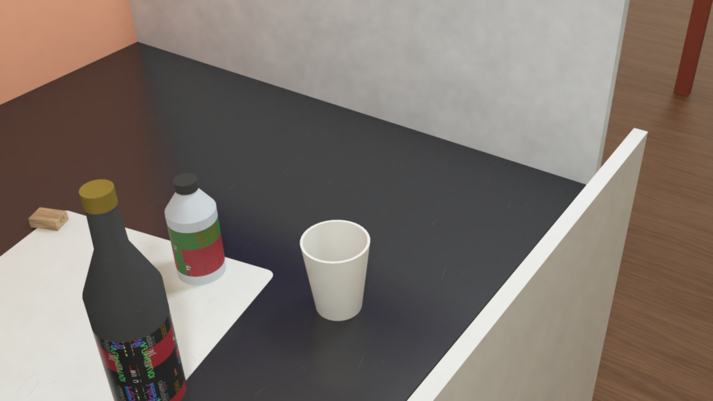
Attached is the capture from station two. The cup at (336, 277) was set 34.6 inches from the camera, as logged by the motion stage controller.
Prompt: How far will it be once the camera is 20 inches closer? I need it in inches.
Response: 14.6 inches

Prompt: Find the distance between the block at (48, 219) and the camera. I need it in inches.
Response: 42.8 inches

